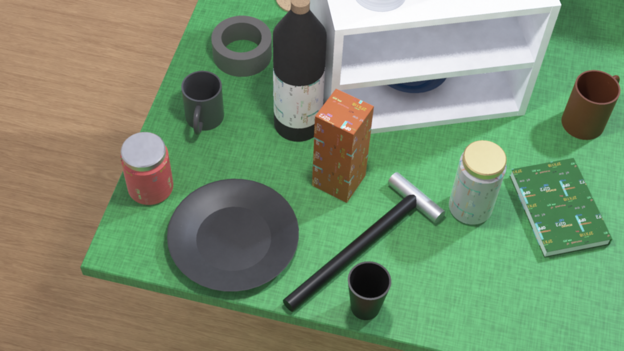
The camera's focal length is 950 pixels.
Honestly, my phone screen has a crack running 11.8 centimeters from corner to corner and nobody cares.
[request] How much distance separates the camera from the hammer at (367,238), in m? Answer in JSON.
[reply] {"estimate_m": 1.58}
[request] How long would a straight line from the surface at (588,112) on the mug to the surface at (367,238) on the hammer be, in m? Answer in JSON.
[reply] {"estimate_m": 0.46}
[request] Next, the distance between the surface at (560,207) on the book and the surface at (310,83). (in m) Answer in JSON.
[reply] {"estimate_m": 0.47}
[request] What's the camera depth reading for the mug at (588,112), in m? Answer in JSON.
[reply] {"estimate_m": 1.68}
